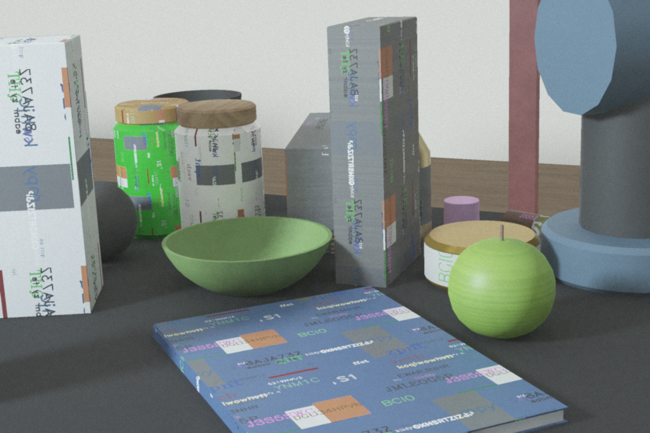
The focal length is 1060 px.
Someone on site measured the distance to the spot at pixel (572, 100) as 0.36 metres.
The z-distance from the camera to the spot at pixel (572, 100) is 0.36 metres.
